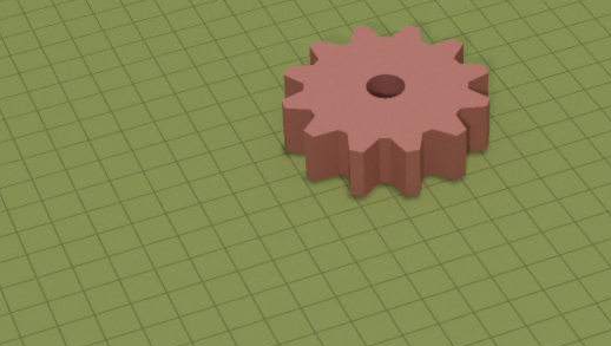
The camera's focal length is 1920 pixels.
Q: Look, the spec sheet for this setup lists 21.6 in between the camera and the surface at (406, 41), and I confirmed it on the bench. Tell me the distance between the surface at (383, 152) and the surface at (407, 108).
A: 0.6 in
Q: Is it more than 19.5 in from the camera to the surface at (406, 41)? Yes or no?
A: yes
